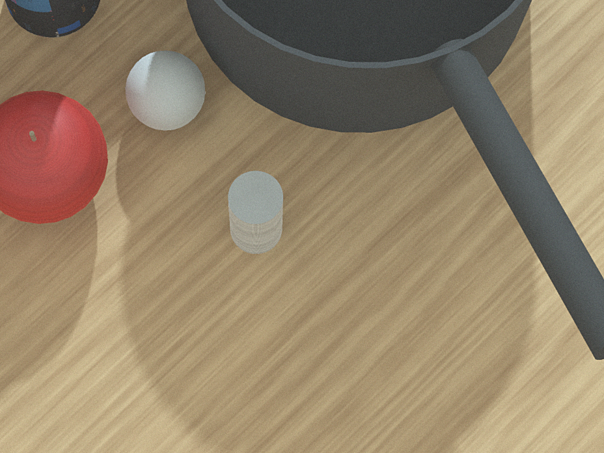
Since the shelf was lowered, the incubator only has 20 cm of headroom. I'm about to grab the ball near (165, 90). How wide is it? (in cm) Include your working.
Depth ≈ 102.4 cm
Endpoints: (137, 62), (193, 118)
Size in the image = √((193 - 137)² + (118 - 62)²) = 79 px
Focal length ≈ 1930 px
Actual size = depth · size in the image / focal length = 102.4 · 79 / 1930 = 4.2 cm
